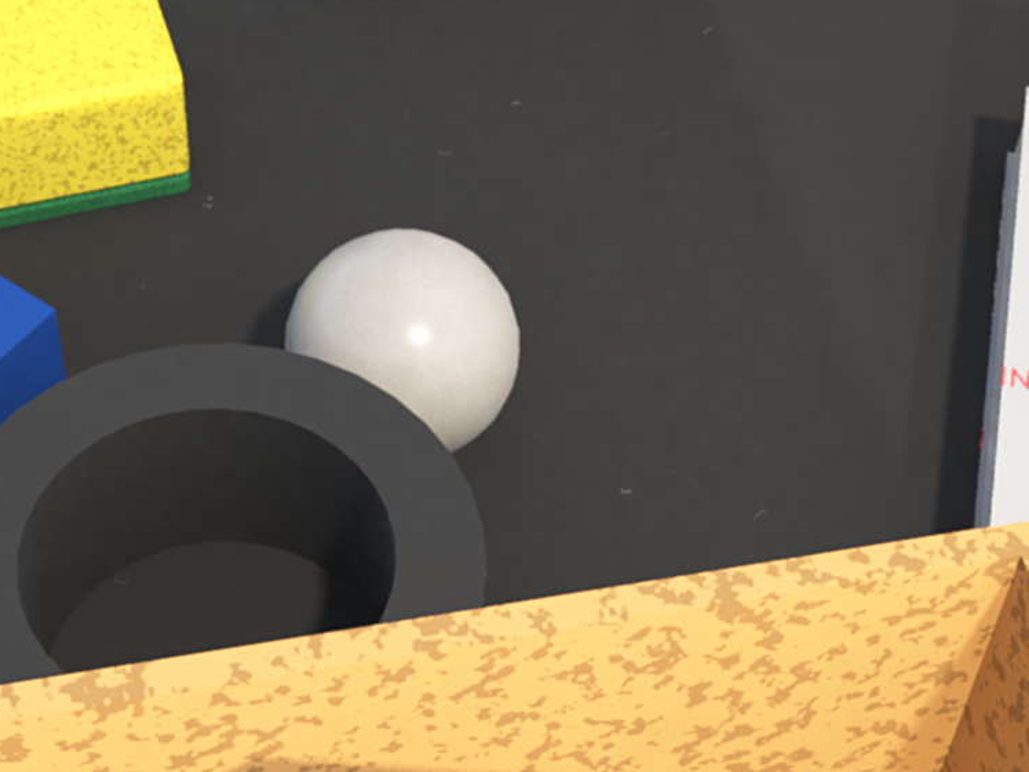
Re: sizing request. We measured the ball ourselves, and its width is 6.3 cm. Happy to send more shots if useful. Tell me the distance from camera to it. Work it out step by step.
Real span ≈ 6.3 cm (your figure)
Endpoints: (318, 263), (511, 383)
Span in the image = √((511 - 318)² + (383 - 263)²) = 227 px
Focal length ≈ 2340 px
Depth = focal length × real span / span in the image = 2340 × 6.3 / 227 = 64.9 cm
